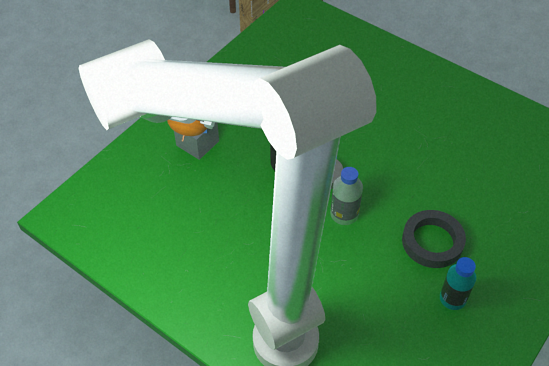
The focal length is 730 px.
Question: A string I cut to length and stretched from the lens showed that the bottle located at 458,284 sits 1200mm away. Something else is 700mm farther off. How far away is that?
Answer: 1900mm

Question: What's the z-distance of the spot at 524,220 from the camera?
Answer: ~1377mm

